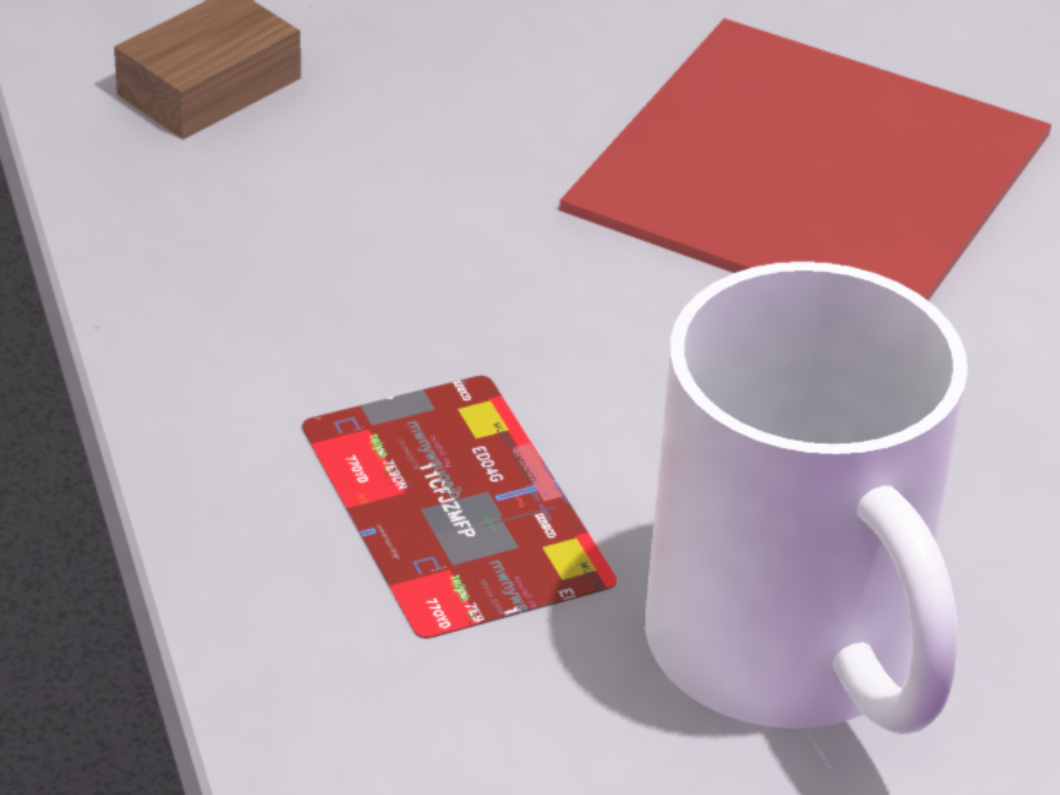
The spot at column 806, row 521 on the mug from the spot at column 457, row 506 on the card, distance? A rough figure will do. About 13 centimetres
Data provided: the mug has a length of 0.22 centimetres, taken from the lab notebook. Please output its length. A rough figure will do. 0.22 centimetres can't be right. It looks like about 11 centimetres.
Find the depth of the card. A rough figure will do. About 77 centimetres
